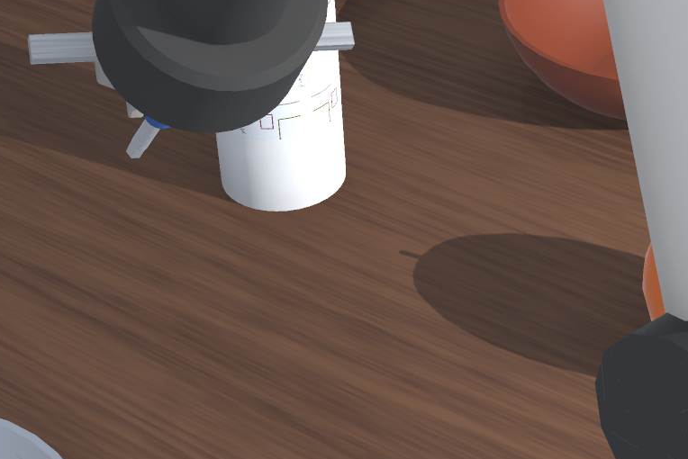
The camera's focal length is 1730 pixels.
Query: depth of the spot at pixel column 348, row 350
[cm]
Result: 72 cm from the camera.
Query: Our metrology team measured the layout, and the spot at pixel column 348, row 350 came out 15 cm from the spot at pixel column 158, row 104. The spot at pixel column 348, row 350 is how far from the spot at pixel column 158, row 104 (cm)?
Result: I get 15 cm.
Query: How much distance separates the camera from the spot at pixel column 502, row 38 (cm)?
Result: The depth is 95 cm.
